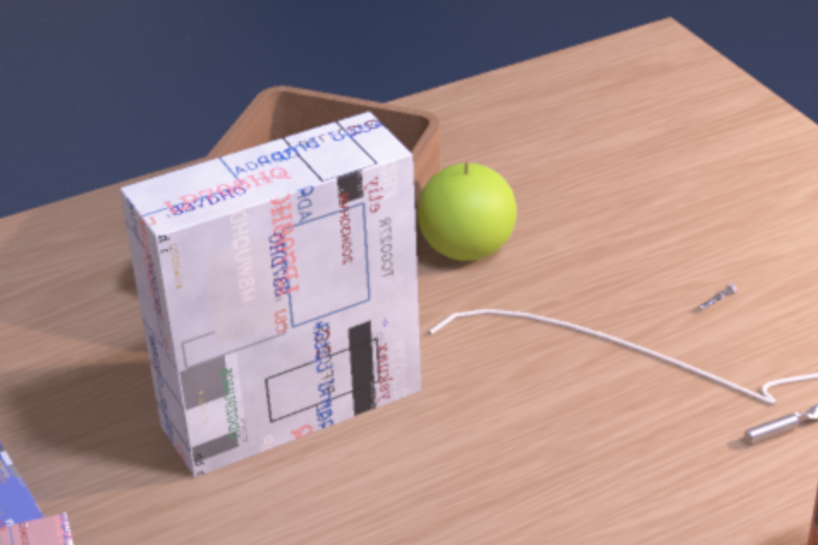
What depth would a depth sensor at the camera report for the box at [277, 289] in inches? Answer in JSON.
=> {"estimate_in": 42.6}
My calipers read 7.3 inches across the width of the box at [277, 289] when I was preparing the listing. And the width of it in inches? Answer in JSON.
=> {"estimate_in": 7.3}
